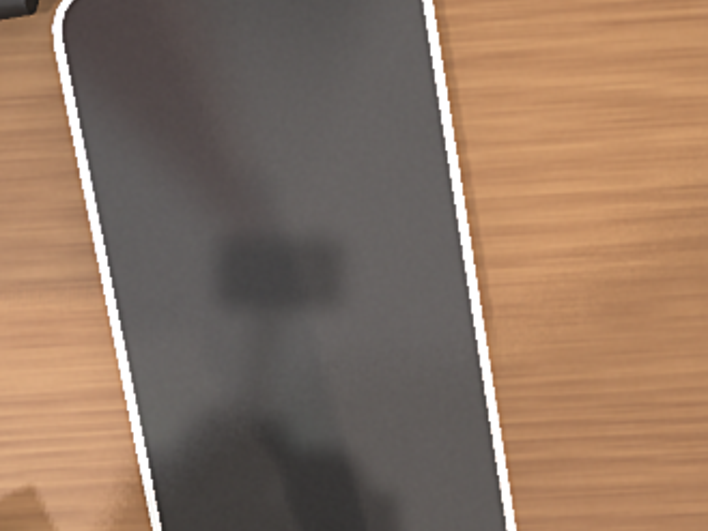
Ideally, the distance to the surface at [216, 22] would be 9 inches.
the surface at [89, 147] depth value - 6 inches
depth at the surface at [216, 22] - 6 inches
